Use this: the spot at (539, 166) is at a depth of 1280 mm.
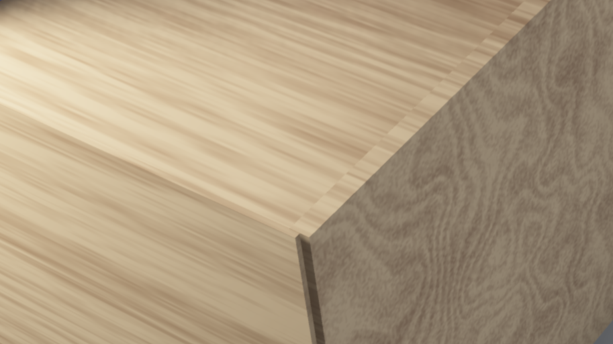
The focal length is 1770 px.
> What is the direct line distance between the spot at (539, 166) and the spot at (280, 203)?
273 mm
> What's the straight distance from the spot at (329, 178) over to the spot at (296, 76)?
106 mm
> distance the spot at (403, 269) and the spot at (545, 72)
181 mm
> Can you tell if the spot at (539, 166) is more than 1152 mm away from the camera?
yes
